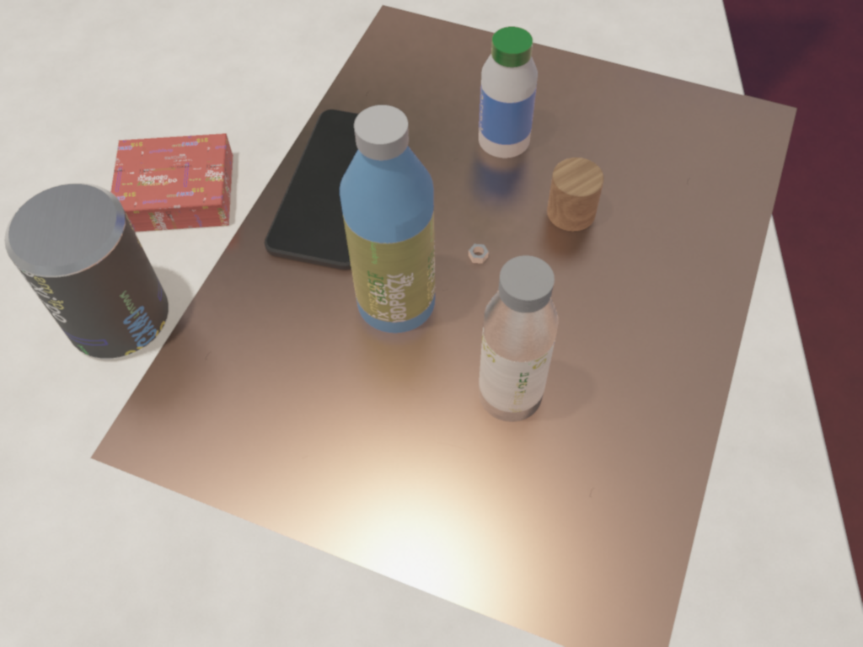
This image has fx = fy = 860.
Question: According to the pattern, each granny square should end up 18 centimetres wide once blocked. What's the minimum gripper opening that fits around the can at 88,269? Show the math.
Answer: Depth ~ 55.0 cm
Edges: (43, 304), (137, 237)
Apparent size = sqrt((137 - 43)**2 + (304 - 237)**2) = 115 px
Real size = depth * apparent size / focal length = 55.0 * 115 / 860 = 7.4 cm
